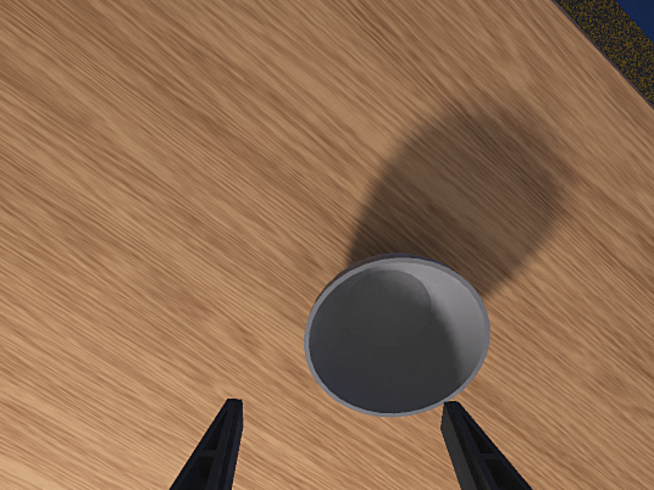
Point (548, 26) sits 275 millimeters from the camera.
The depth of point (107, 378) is 355 millimeters.
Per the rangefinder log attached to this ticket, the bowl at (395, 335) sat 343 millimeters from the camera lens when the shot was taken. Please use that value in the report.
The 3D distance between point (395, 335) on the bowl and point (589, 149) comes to 168 millimeters.
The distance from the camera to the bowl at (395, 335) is 343 millimeters.
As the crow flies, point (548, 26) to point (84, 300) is 330 millimeters.
